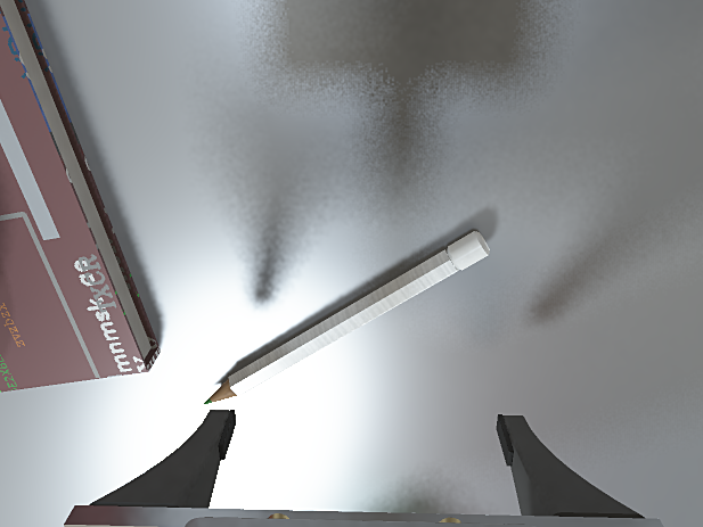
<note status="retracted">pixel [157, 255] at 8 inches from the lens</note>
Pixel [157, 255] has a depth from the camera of 7 inches.
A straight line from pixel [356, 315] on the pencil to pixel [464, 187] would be 1.9 inches long.
